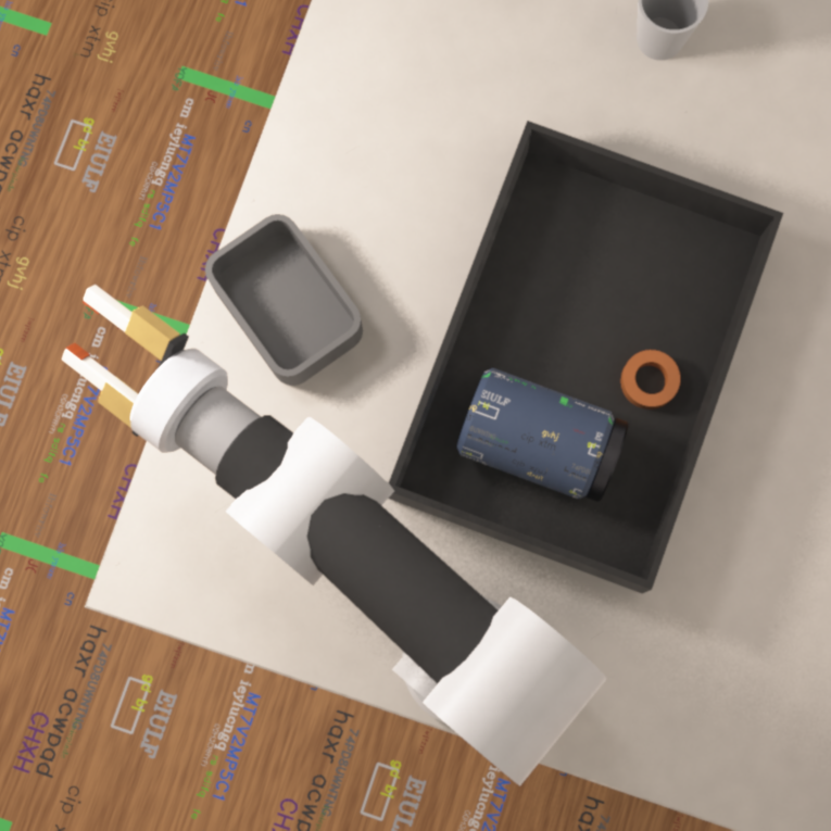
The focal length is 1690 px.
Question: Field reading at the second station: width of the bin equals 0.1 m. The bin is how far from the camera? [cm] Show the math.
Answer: Actual span = 10.0 cm (from the question)
Edge pixels: (242, 330), (327, 268)
Span in pixels = √((327 - 242)² + (330 - 268)²) = 105 px
Distance from the camera = focal length · actual span / span in pixels = 1690 · 10.0 / 105 = 161.0 cm
